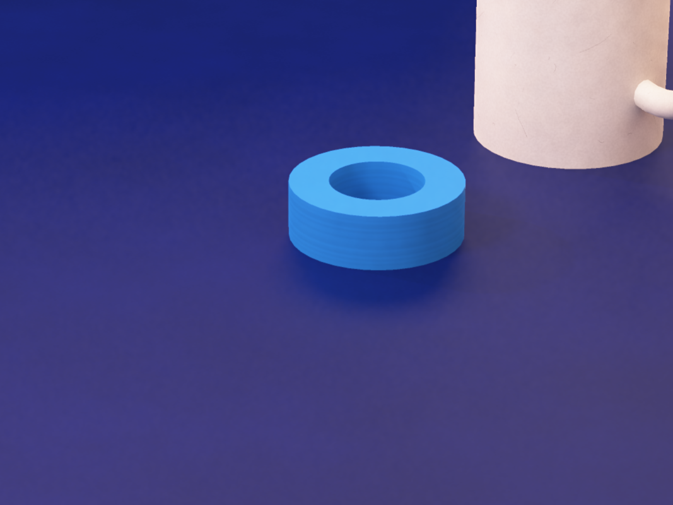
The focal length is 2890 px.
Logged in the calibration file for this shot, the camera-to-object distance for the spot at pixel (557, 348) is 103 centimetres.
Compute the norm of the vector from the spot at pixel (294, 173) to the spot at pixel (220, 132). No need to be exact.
10 centimetres
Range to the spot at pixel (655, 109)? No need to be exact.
117 centimetres
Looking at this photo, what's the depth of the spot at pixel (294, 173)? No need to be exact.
112 centimetres
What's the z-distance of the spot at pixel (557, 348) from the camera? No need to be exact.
103 centimetres
